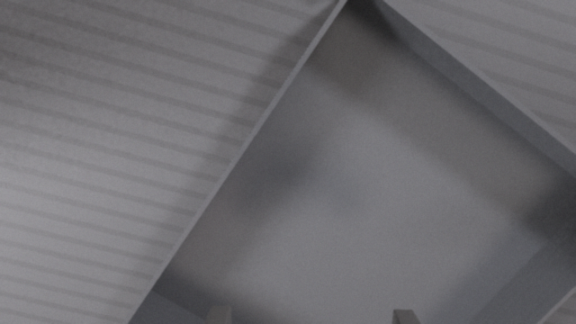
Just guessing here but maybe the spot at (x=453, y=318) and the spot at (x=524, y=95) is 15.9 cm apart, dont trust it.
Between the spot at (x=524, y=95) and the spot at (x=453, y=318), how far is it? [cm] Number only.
15.2
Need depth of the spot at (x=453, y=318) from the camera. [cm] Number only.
23
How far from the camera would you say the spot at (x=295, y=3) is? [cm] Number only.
18.2
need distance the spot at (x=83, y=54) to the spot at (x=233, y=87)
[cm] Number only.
8.6
